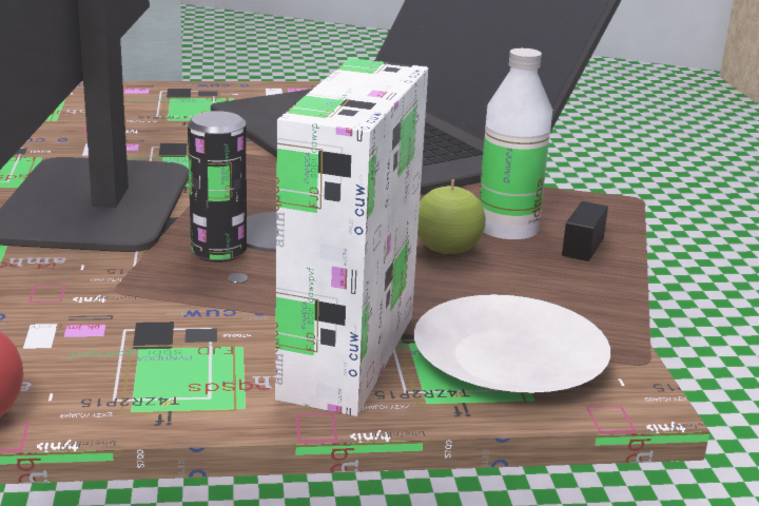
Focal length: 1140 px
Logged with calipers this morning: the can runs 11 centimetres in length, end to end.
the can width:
4 centimetres.
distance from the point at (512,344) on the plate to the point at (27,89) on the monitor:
36 centimetres.
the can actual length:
11 centimetres.
